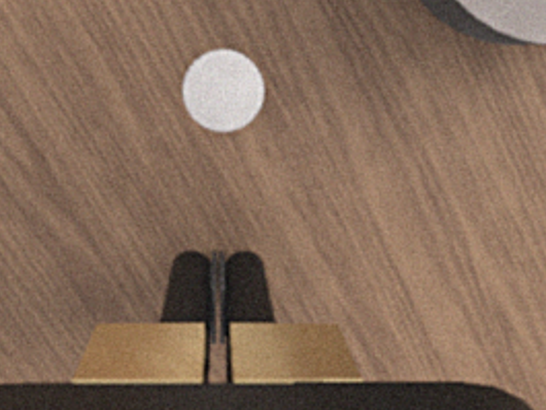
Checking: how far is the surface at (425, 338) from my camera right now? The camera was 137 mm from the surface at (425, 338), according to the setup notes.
137 mm
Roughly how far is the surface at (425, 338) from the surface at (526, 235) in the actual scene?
36 mm
